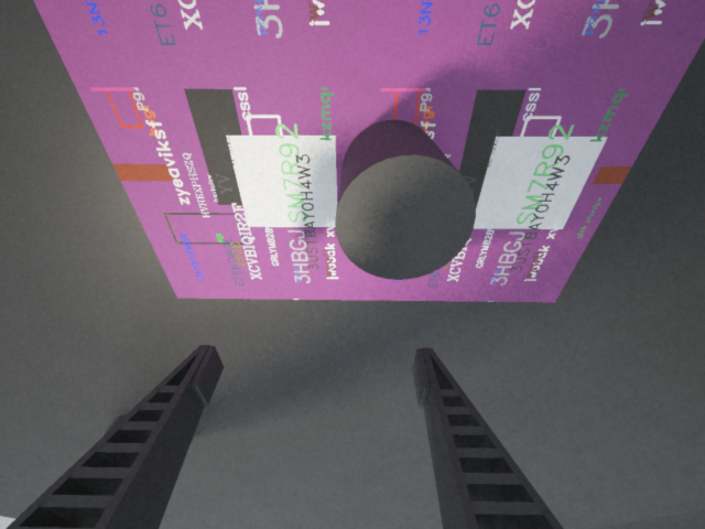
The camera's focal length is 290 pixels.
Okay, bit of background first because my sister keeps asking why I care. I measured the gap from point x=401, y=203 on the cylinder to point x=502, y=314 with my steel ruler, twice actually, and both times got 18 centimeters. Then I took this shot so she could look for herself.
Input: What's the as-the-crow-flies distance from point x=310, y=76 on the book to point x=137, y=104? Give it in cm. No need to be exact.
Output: about 7 centimeters
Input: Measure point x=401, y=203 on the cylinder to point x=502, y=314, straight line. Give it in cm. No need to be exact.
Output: 18 centimeters
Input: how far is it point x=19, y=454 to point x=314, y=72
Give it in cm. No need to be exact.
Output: about 63 centimeters
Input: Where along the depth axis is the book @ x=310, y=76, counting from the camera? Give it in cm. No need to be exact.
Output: about 12 centimeters
